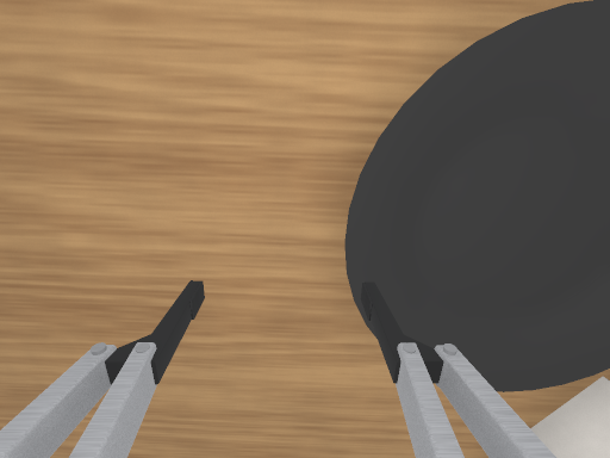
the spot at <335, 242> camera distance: 21.2 cm.
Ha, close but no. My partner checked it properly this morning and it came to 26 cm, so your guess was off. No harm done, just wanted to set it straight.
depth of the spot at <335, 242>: 26 cm.
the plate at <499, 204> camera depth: 24.1 cm.
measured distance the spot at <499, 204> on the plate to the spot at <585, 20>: 12.2 cm.
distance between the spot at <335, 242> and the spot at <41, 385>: 35.3 cm.
